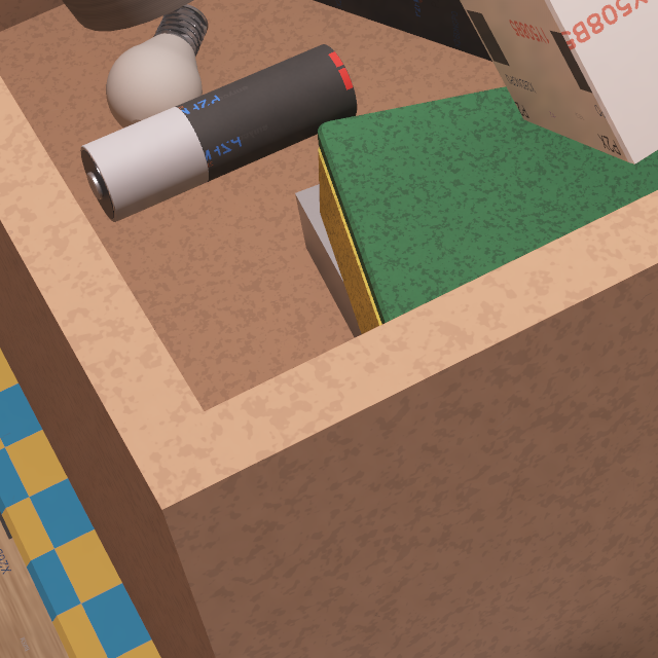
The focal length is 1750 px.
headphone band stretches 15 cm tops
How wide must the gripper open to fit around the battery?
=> approx. 2 cm
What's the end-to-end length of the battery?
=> approx. 7.2 cm
